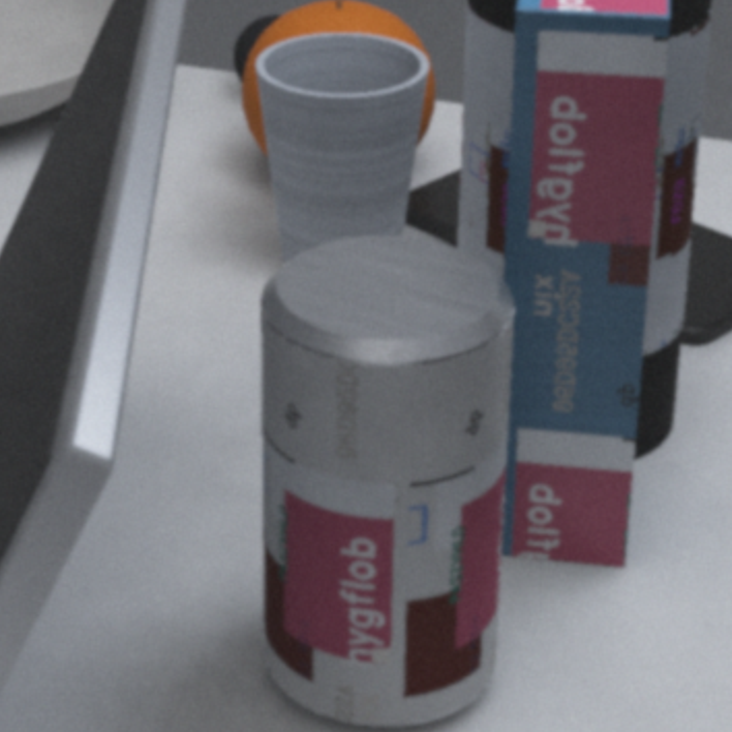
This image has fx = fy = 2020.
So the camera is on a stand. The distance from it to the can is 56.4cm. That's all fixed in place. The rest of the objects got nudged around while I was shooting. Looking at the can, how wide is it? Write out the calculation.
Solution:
Depth ≈ 56.4 cm (given)
Edge pixels: (263, 481), (503, 481)
Span in pixels = 503 - 263 = 240 px
Physical span = depth · span in pixels / focal length = 56.4 · 240 / 2020 = 6.7 cm
